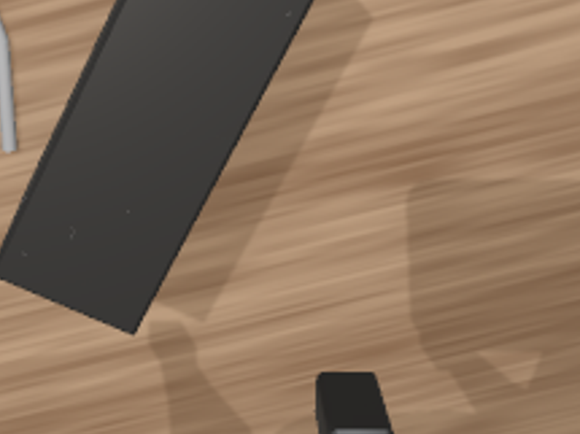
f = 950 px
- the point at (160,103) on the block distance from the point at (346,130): 9.1 cm
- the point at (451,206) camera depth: 31.9 cm
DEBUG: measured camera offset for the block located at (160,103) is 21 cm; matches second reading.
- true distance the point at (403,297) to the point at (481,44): 8.3 cm
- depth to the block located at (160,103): 21 cm
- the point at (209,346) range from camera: 30.6 cm
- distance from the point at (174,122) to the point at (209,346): 11.2 cm
